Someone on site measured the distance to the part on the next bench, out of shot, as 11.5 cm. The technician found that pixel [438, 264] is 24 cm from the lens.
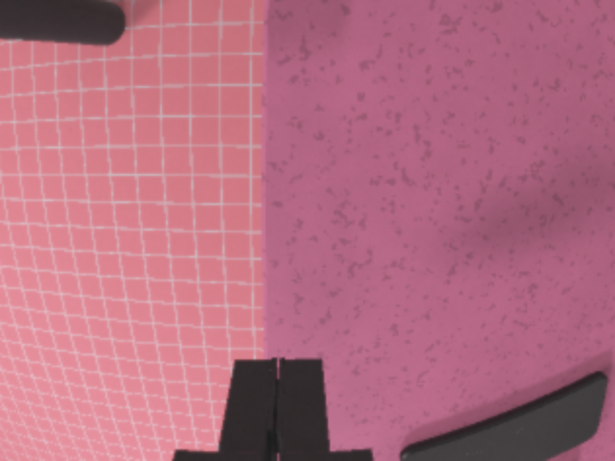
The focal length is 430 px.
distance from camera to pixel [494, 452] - 29.5 cm
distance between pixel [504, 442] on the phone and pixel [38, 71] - 113.3 cm
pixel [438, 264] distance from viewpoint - 24 cm
